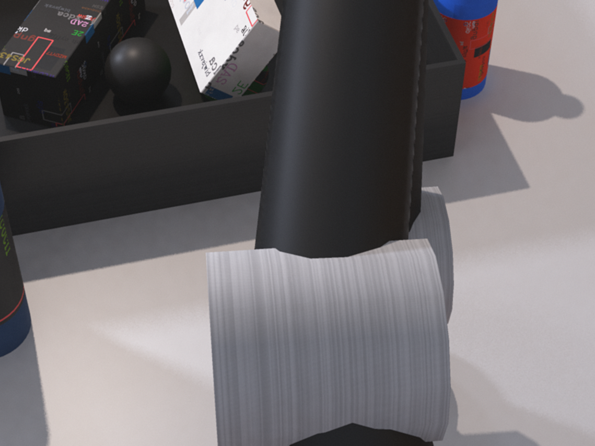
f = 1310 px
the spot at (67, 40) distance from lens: 129cm.
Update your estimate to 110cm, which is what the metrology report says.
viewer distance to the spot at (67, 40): 110cm.
